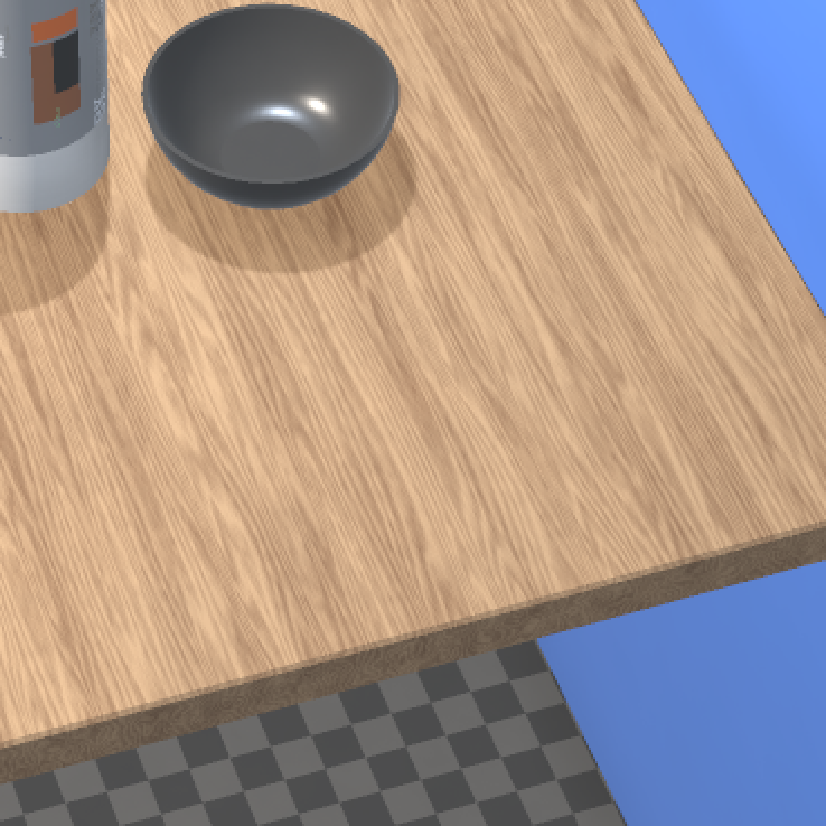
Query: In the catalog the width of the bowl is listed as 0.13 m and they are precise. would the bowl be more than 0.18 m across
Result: no
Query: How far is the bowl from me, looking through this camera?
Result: about 1.99 m
